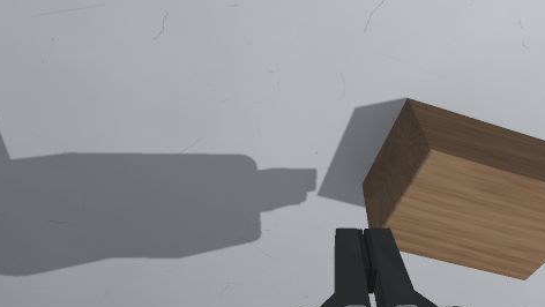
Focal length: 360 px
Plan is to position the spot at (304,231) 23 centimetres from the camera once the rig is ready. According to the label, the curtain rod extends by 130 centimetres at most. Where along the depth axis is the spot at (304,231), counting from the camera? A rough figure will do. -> 22 centimetres
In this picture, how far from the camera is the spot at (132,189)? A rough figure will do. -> 21 centimetres
